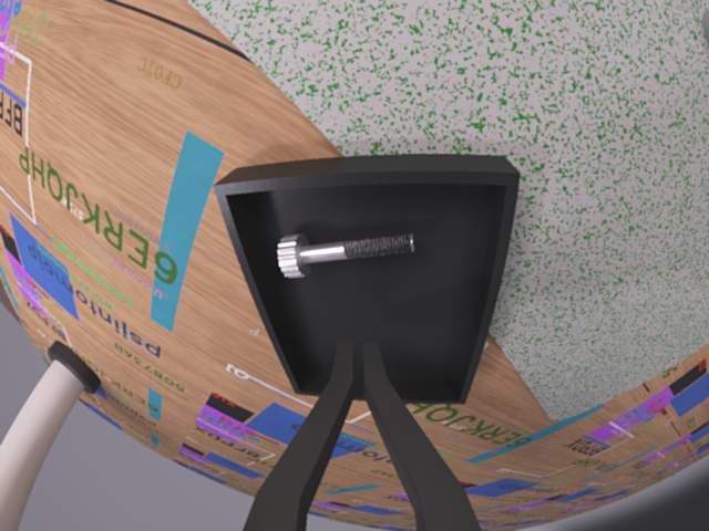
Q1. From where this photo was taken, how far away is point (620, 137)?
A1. Approx. 68 mm.

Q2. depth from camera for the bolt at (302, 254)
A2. Approx. 100 mm.

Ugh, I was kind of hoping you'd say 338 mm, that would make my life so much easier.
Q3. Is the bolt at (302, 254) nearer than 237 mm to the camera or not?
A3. Yes.

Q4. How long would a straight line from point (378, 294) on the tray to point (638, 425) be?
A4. Approx. 306 mm.

